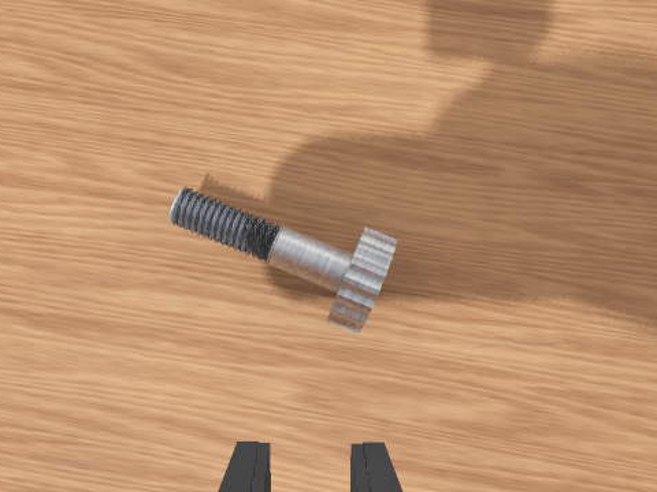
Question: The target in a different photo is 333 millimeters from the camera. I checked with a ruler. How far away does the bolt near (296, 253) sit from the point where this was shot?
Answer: The bolt near (296, 253) sits about 217 millimeters away.

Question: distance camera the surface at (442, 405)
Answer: Close to 236 millimeters.

